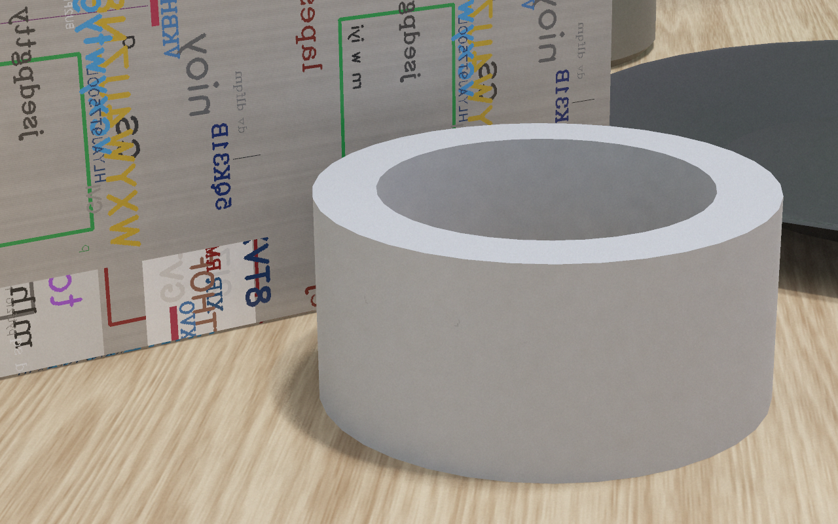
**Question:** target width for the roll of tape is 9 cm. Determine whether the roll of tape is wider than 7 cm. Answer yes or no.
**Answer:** yes

